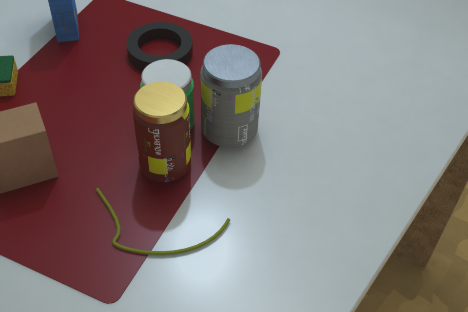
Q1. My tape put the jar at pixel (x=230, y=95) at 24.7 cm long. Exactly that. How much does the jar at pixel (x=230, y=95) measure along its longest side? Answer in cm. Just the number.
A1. 24.7

